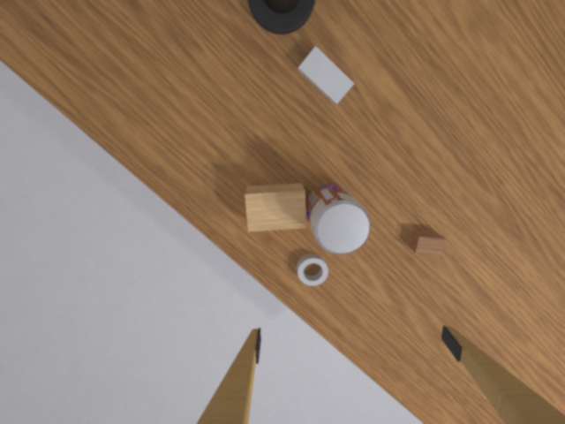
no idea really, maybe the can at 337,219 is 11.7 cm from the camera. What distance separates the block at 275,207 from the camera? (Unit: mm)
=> 461 mm
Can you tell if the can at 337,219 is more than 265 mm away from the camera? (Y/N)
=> Y
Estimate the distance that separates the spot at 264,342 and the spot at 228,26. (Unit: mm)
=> 1410 mm
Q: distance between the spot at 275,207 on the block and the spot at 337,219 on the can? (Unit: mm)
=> 95 mm
